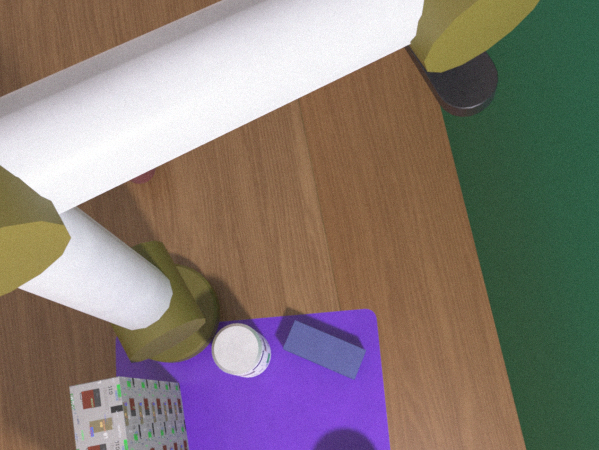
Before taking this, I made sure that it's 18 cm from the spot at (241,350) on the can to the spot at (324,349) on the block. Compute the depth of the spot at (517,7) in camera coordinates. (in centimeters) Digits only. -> 73.2
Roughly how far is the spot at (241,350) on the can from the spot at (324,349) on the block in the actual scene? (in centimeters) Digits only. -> 18
